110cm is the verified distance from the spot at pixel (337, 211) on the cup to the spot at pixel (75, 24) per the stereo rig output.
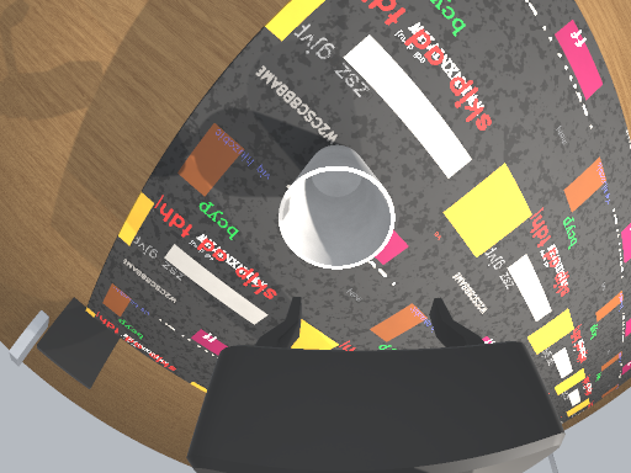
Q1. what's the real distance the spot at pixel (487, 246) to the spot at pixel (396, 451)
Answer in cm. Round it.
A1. ~31cm

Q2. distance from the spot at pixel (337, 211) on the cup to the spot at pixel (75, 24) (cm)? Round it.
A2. 110cm

